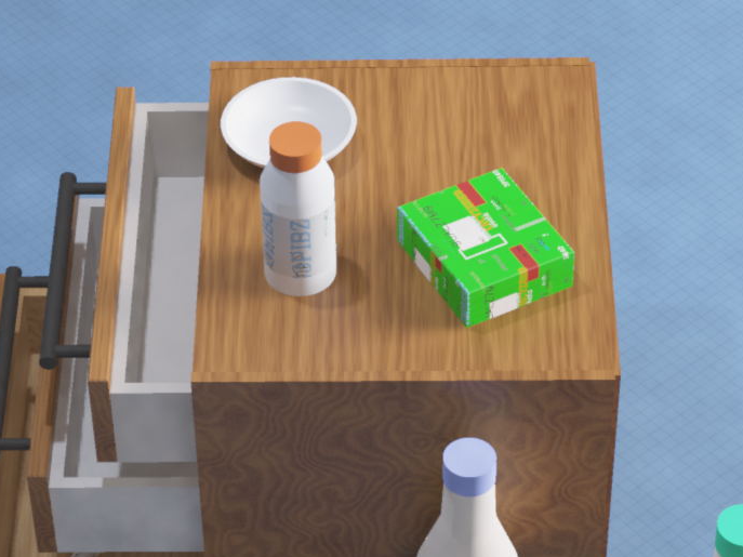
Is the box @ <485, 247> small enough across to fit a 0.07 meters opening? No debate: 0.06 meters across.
Yes.

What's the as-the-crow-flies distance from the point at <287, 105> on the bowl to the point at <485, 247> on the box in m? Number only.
0.15

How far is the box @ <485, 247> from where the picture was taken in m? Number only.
1.25

